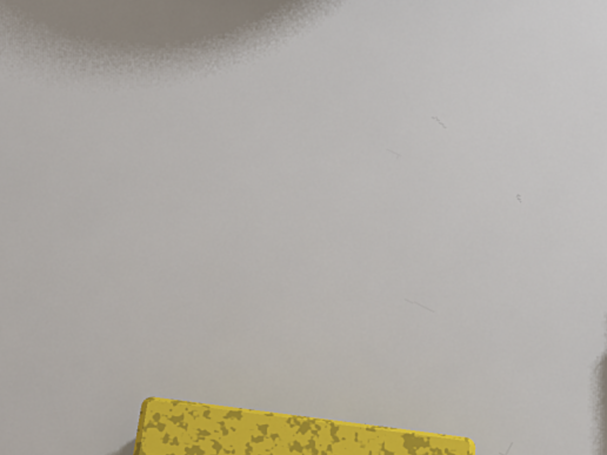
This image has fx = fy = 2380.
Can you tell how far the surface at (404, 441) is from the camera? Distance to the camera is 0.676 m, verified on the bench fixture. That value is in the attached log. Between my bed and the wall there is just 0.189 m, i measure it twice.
It's 0.676 m, as stated.
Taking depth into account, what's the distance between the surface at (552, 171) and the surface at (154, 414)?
It comes to 0.156 m.
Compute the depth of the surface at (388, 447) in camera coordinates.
0.675 m.
